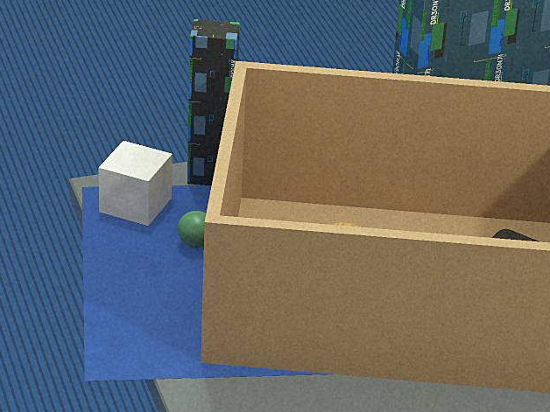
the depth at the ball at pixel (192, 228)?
I'd estimate 191 centimetres.
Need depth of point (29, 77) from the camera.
It's roughly 373 centimetres from the lens.
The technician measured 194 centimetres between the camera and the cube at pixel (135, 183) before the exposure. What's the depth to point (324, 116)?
The depth is 194 centimetres.
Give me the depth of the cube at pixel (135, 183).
It's 194 centimetres, as stated.
